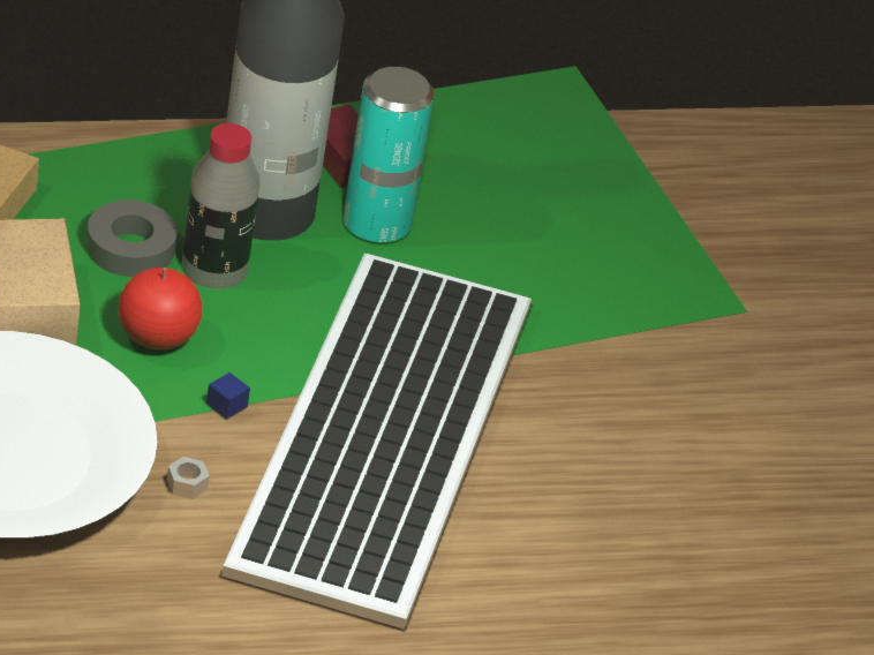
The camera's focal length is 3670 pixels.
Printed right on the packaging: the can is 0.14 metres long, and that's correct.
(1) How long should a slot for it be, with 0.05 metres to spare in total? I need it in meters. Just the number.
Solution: 0.19
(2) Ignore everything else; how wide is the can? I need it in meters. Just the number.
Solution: 0.05
